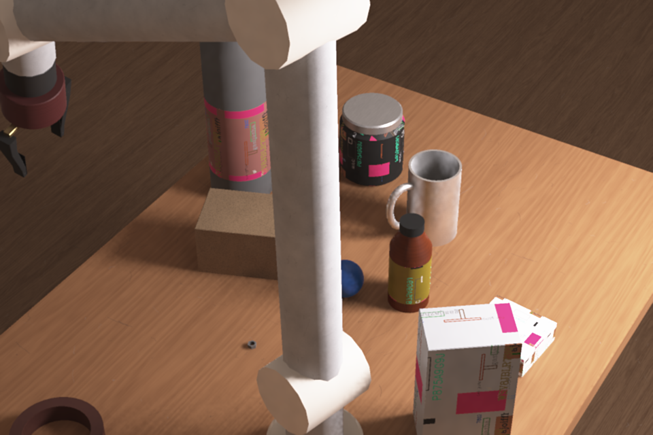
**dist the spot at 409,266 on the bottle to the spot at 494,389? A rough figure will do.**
23 centimetres

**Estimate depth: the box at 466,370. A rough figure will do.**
133 centimetres

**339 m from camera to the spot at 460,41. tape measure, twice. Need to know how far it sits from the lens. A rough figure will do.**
Roughly 339 centimetres. The 339 m figure must have the wrong number or unit.

